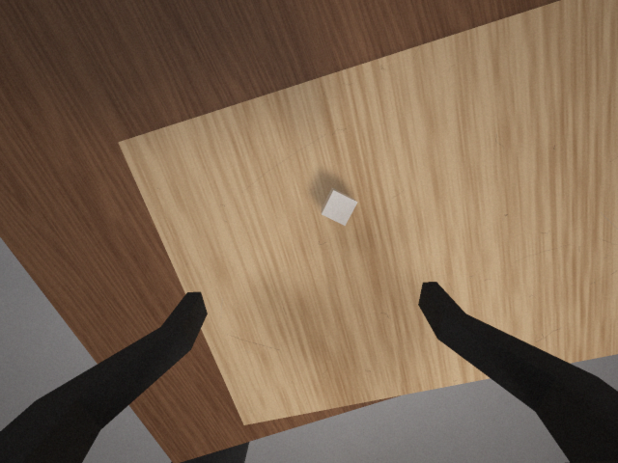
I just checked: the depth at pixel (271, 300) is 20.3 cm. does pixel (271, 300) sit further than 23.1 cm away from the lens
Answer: Nope.
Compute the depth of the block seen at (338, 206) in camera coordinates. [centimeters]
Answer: 16.4 cm.
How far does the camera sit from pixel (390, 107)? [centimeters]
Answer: 16.4 cm.
